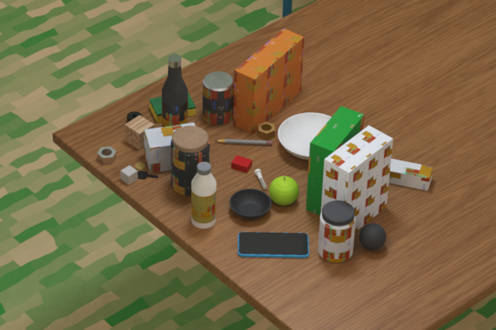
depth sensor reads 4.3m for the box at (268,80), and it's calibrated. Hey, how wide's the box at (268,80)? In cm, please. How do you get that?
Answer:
Depth ≈ 430.0 cm (your figure)
Edge pixels: (233, 111), (303, 48)
Size in pixels = √((303 - 233)² + (111 - 48)²) = 94 px
Focal length ≈ 1810 px
Actual size = depth × size in pixels / focal length = 430.0 × 94 / 1810 = 22.3 cm
